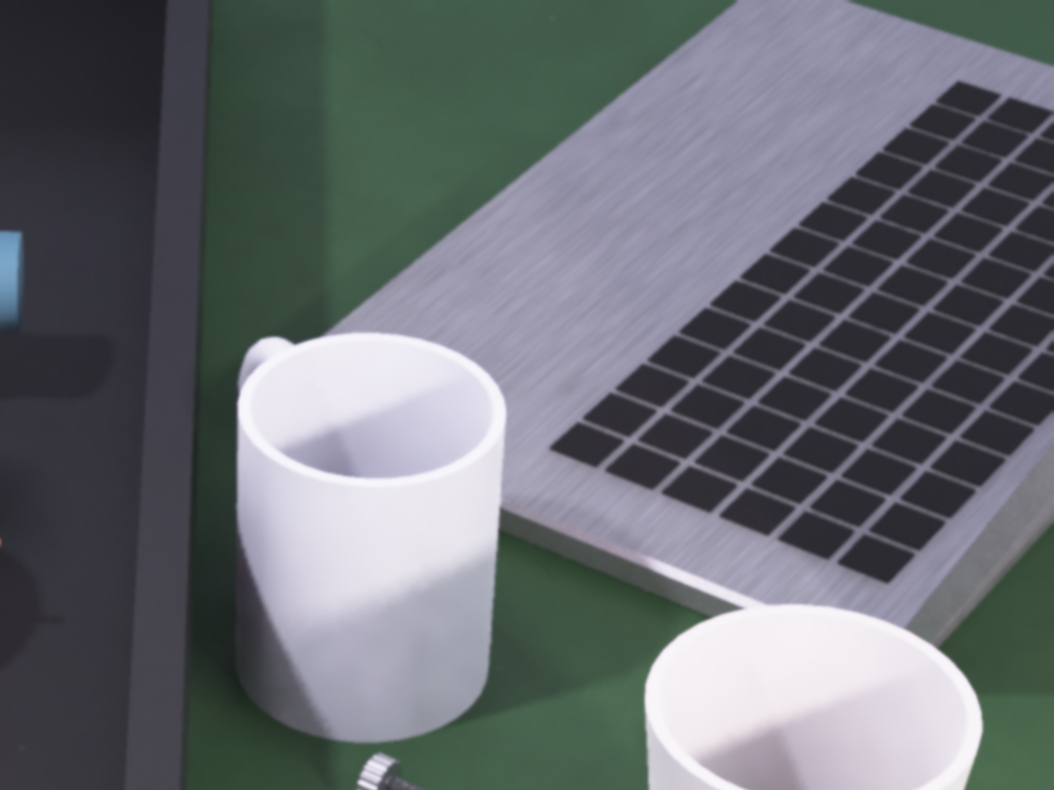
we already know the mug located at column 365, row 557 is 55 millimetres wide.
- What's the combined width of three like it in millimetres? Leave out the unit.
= 165
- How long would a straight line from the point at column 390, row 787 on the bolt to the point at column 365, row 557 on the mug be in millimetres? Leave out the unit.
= 49
